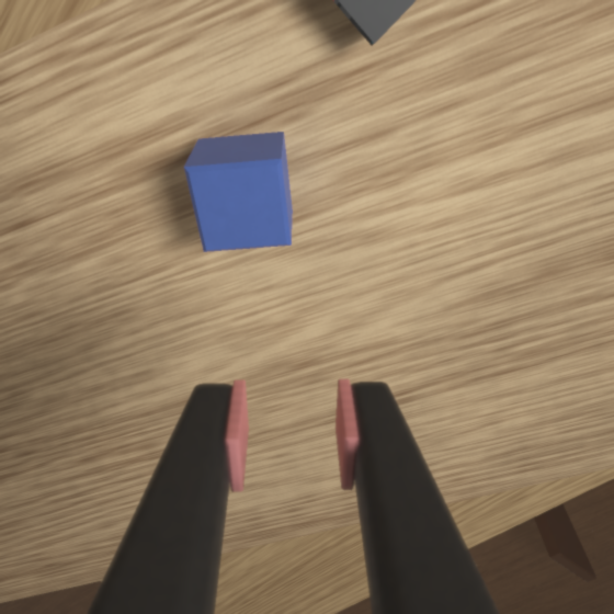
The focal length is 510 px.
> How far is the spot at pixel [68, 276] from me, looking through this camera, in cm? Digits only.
20
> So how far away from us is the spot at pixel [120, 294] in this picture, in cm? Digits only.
21
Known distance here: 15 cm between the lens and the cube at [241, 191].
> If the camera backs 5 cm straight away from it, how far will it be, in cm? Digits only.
20
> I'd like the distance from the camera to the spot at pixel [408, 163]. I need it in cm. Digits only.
17
